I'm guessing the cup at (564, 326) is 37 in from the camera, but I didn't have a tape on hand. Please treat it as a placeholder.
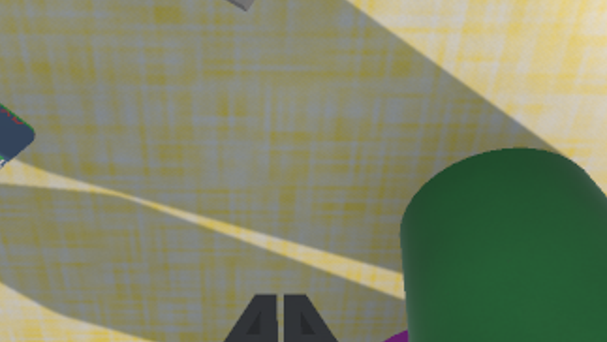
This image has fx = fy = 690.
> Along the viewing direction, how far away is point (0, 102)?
about 6.1 in
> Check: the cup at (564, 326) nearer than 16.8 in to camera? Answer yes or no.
yes
